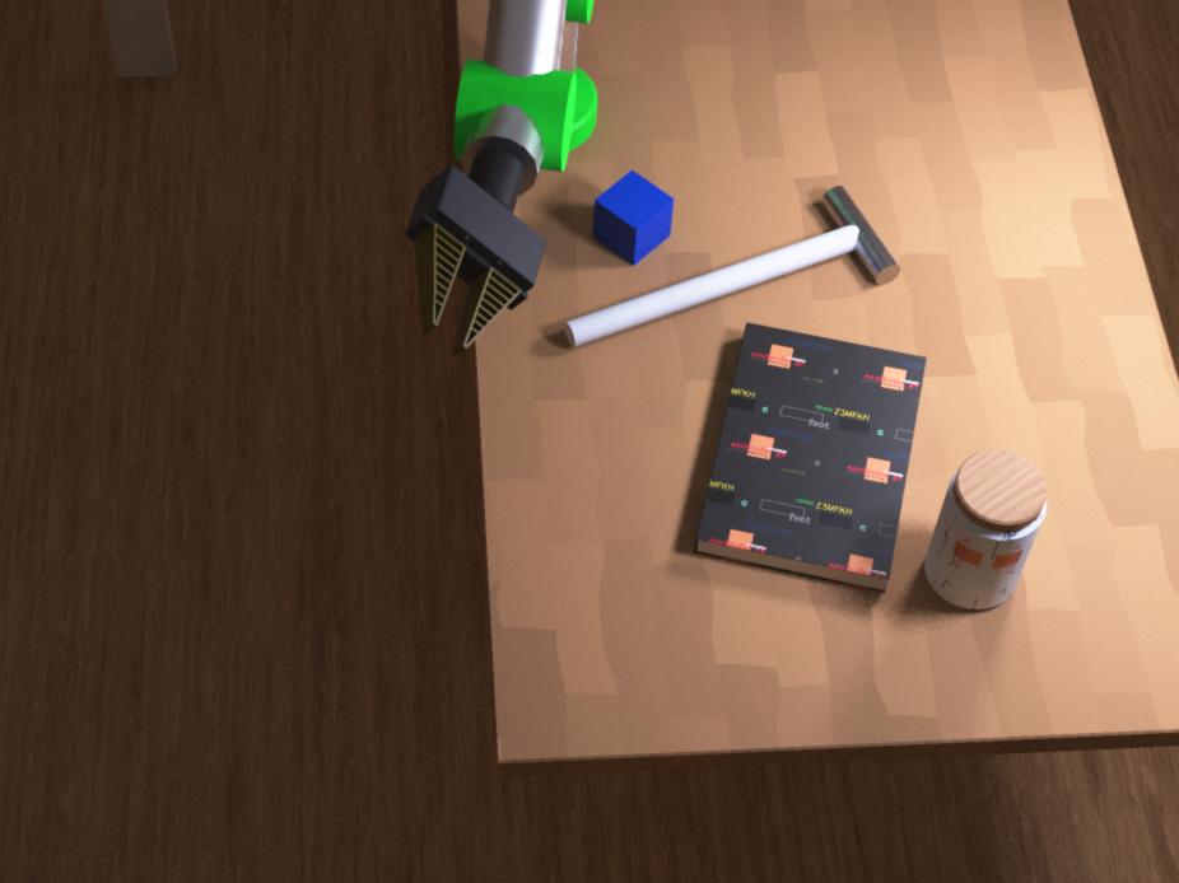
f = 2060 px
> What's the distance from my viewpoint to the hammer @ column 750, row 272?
1.96 m
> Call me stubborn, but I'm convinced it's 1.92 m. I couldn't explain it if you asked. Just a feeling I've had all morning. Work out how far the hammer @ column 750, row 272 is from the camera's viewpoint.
1.96 m
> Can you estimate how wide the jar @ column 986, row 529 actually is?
0.08 m
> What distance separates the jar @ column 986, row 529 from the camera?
1.68 m
